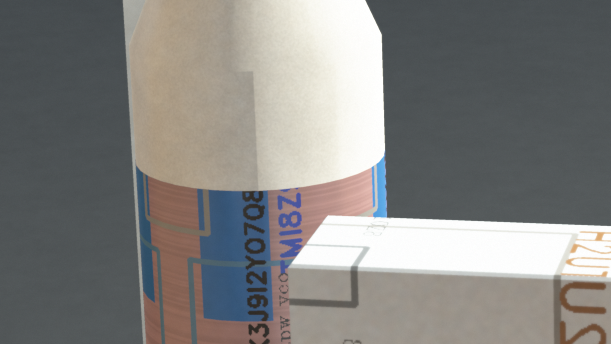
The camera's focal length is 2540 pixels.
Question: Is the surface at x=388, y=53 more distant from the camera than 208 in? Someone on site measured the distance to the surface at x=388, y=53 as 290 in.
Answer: Yes

